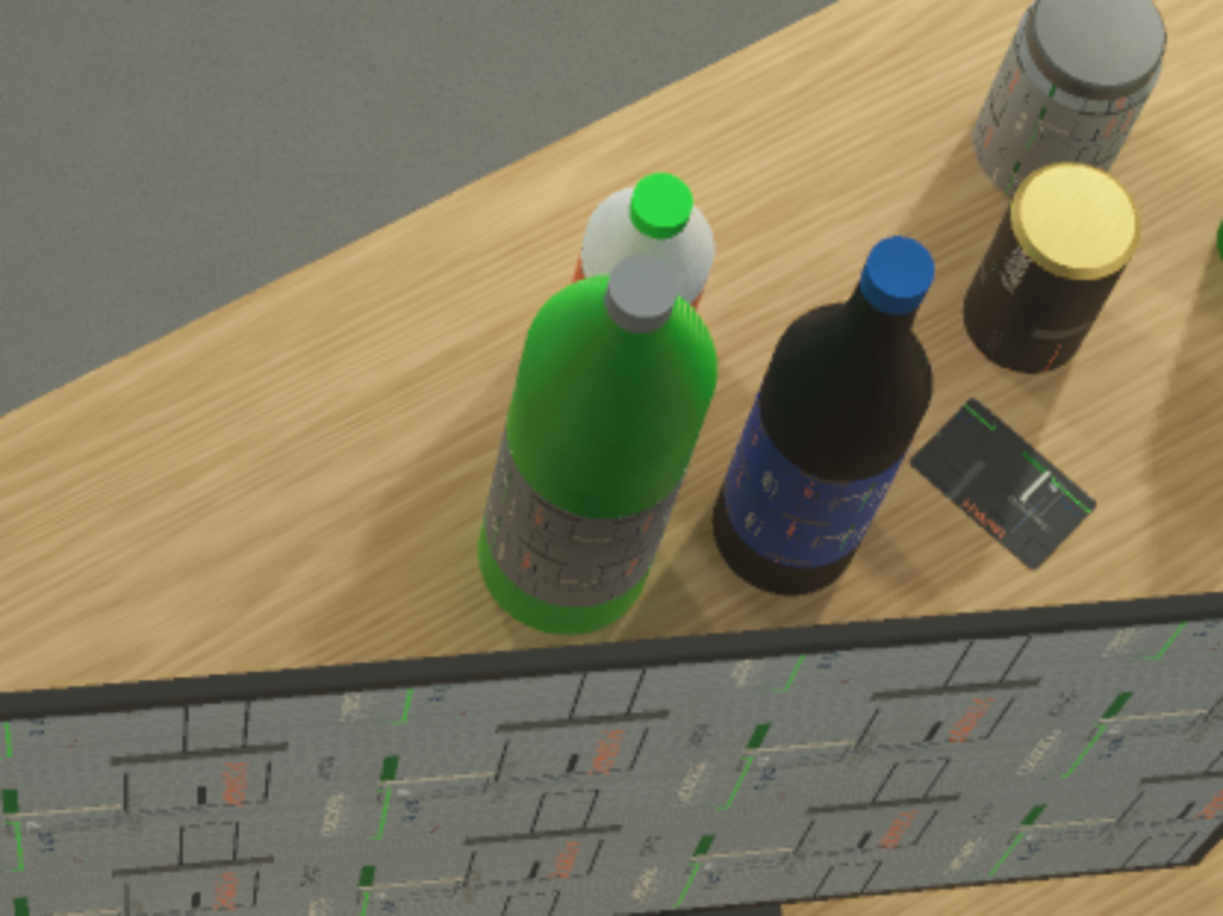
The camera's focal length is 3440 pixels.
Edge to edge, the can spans 6 cm.
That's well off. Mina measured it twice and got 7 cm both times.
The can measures 7 cm across.
